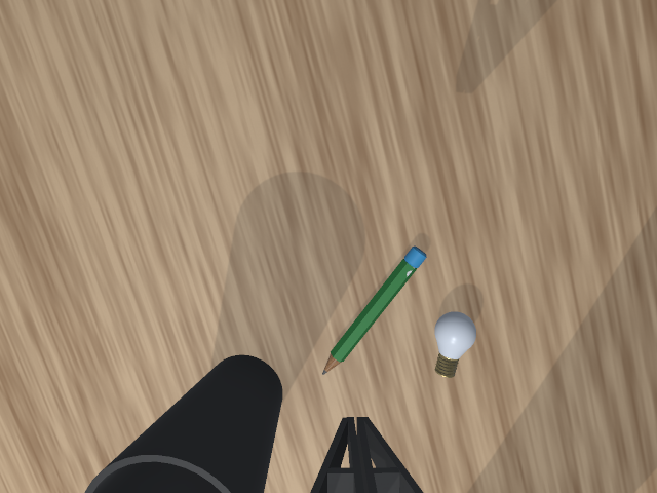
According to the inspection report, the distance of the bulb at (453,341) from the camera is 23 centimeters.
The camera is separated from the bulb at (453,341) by 23 centimeters.
